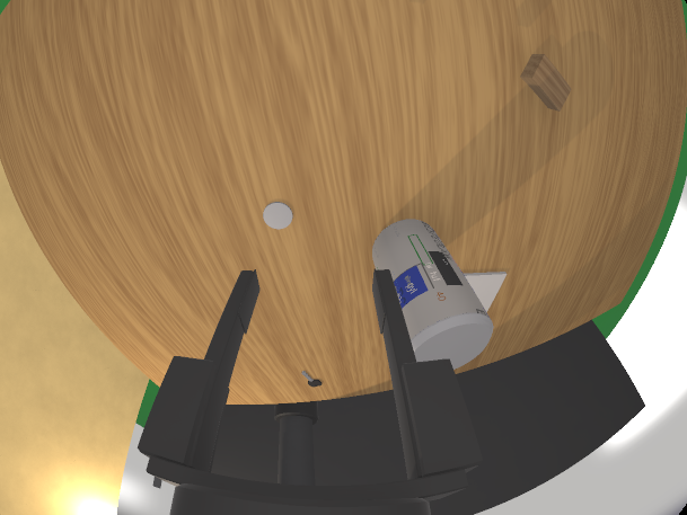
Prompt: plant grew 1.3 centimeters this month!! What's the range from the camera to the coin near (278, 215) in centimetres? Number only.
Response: 22.1

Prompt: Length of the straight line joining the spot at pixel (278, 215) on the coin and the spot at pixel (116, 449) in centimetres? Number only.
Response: 63.9

